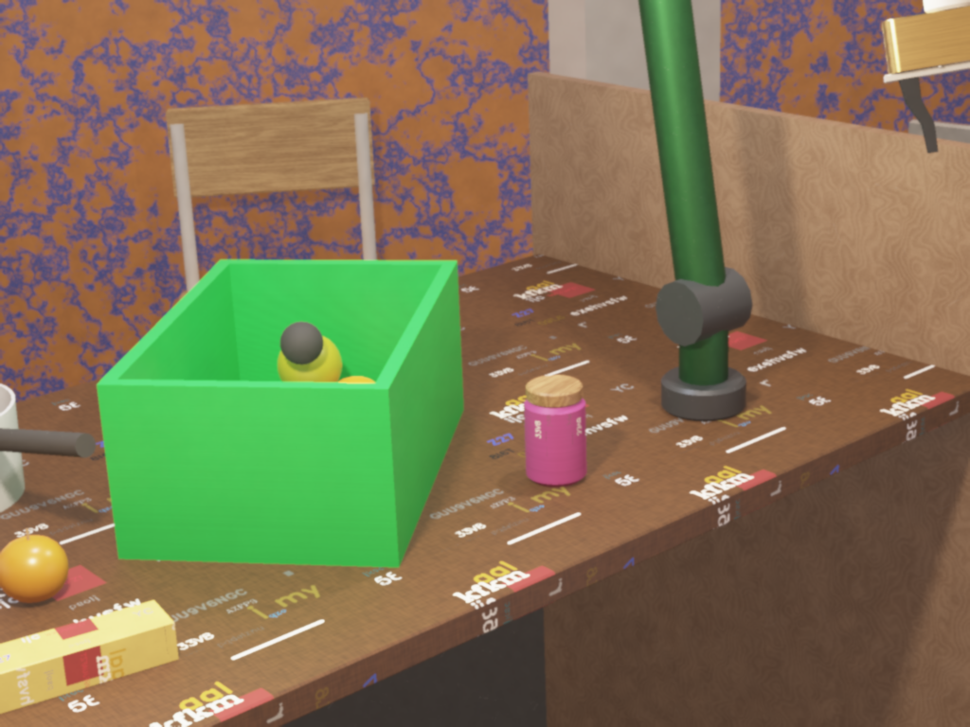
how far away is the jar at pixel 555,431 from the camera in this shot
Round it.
approx. 1.6 metres

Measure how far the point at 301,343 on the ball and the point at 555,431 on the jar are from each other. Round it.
approx. 0.3 metres

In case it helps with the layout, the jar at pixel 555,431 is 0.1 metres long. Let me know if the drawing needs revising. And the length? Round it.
0.1 metres

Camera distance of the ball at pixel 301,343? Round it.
approx. 1.6 metres

